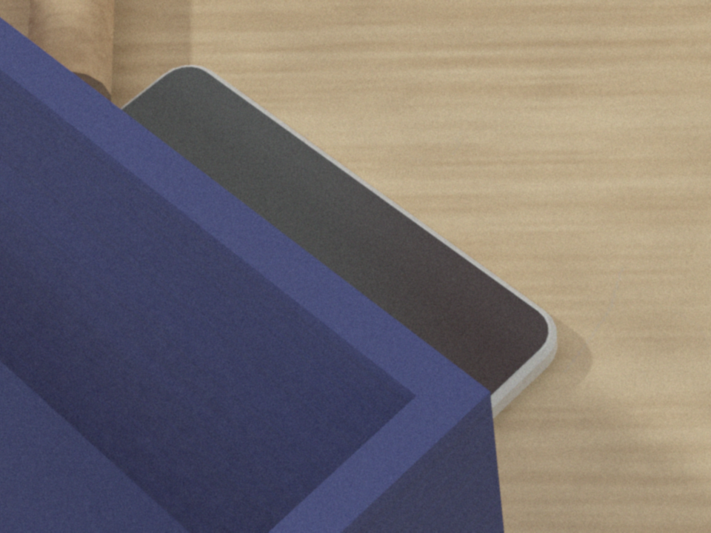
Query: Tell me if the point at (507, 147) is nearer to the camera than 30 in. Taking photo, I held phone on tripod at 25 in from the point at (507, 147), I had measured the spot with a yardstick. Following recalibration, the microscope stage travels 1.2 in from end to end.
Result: Yep.
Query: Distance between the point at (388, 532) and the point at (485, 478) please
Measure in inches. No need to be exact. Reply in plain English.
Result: Straight line: 1 in.
